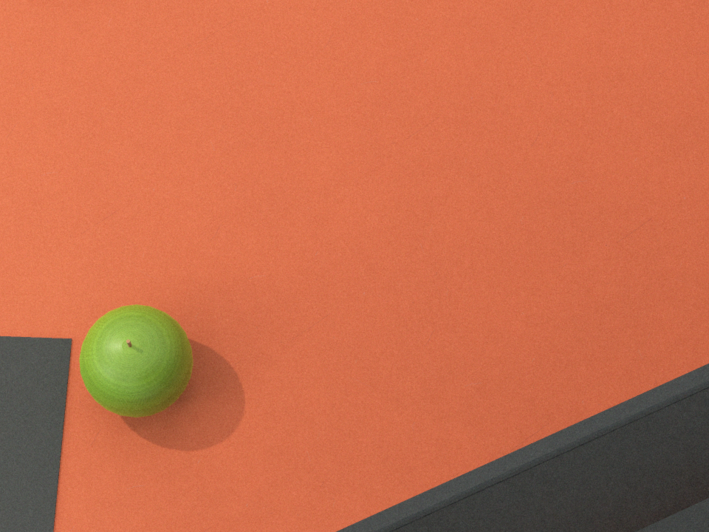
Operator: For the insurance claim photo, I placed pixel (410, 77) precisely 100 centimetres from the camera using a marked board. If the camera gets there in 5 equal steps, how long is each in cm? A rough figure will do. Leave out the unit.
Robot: 20
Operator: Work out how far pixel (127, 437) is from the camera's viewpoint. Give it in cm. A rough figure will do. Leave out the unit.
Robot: 93
